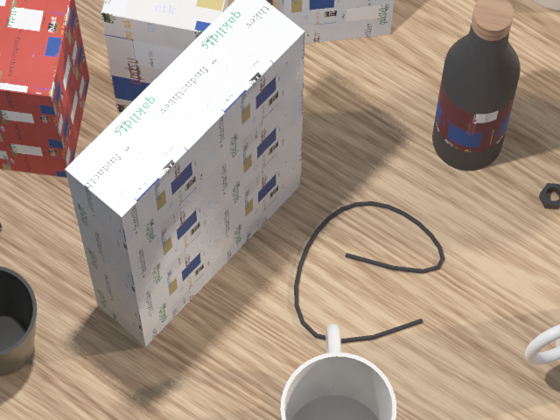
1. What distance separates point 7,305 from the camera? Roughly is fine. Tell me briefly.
Relative to the camera, point 7,305 sits at a depth of 6 feet.
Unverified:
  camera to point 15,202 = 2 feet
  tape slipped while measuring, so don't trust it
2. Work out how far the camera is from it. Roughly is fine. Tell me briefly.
The depth of point 15,202 is 6 feet.
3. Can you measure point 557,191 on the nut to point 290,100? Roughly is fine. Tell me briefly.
As the crow flies, point 557,191 on the nut to point 290,100 is 1 foot.
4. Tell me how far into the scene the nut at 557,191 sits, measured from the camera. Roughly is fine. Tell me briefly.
Along the camera's viewing axis, the nut at 557,191 is 6 feet out.
